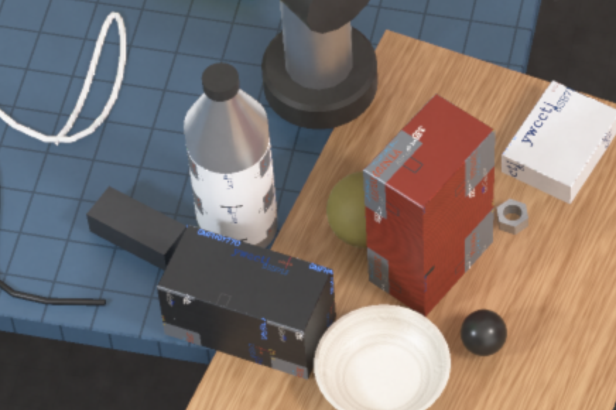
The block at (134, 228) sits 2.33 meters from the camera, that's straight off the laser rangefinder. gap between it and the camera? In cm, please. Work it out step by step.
Distance from the camera ≈ 233.0 cm (given)
No estimate is needed, so the answer is 233.0 cm.
